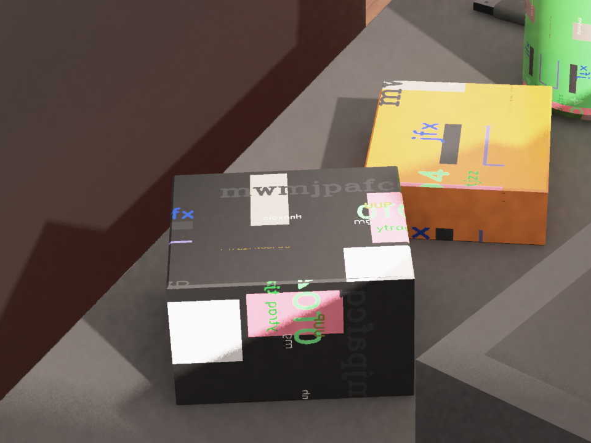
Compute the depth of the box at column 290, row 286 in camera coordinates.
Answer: About 59.5 cm.
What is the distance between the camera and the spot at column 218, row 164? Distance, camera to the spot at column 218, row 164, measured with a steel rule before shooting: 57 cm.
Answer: 57 cm.
